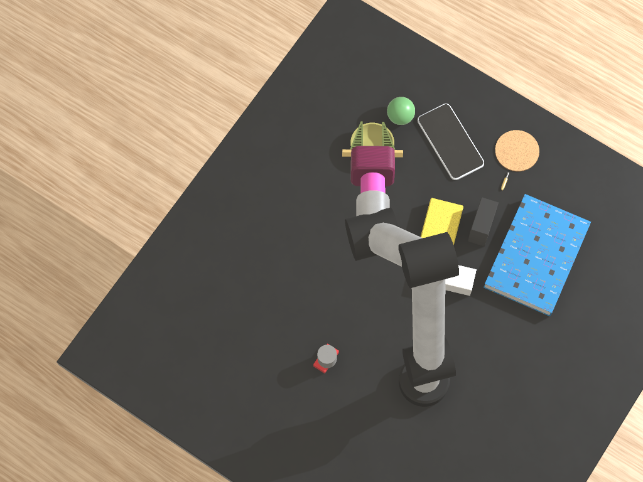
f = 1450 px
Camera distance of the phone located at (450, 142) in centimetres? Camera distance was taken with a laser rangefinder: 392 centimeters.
392 centimeters

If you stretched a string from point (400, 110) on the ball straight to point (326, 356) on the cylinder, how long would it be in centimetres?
approx. 70 centimeters

